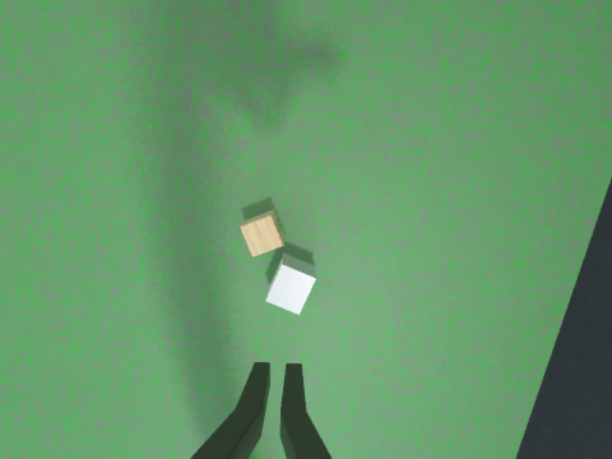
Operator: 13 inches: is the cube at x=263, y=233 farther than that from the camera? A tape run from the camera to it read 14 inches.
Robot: Yes.
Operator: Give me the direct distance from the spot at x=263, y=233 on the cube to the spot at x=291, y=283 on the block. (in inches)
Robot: 2.1 inches.
